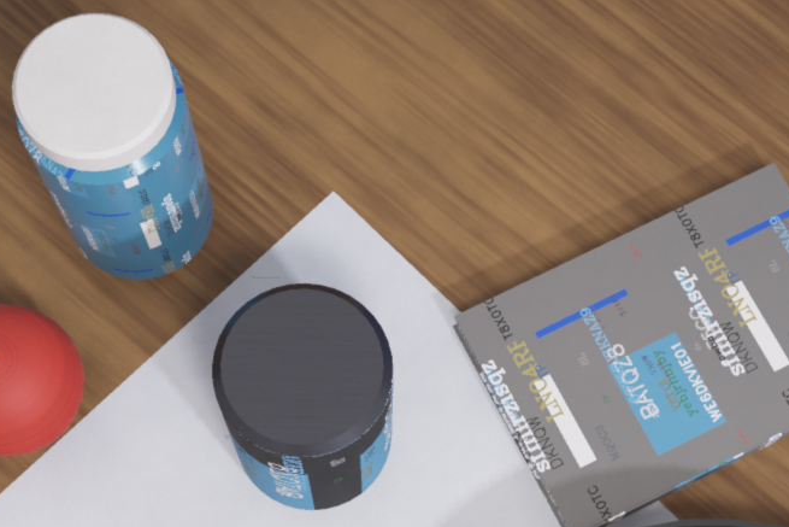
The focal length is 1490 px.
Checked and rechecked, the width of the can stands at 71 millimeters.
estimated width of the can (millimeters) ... 71
